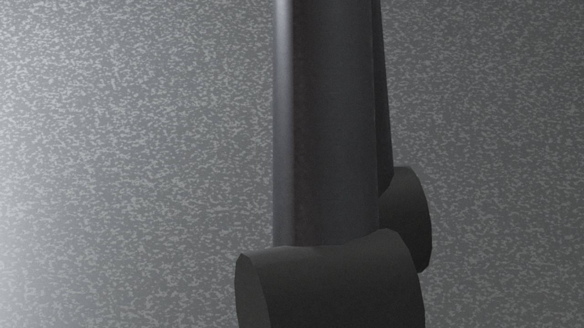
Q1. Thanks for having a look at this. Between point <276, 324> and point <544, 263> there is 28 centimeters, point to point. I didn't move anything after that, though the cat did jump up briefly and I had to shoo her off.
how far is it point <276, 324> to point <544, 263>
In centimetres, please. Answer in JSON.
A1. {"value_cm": 28}

